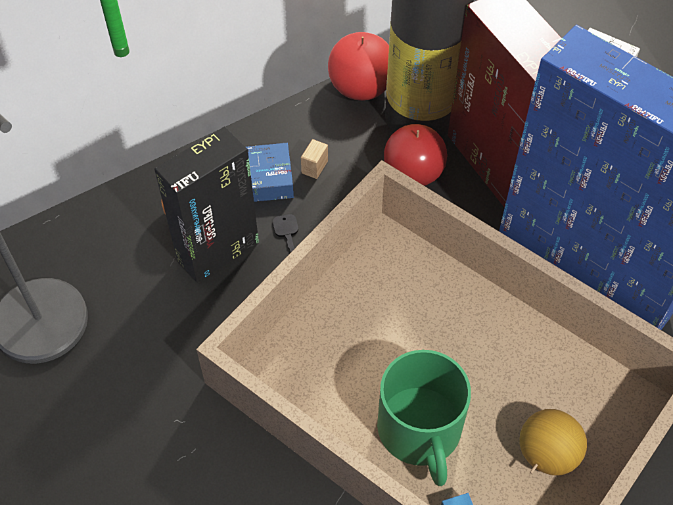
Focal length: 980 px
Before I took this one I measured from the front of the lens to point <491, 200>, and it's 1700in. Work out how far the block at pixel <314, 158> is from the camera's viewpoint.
44.9in
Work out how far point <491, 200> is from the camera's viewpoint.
It looks closer to 45.2in, so I'd double-check that 1700in.
